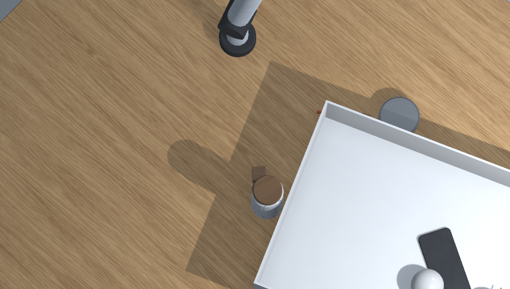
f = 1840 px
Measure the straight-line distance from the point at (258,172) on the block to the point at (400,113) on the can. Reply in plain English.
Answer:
Just about 0.32m.
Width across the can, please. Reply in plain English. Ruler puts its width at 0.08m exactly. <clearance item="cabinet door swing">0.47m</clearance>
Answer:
0.08m wide.
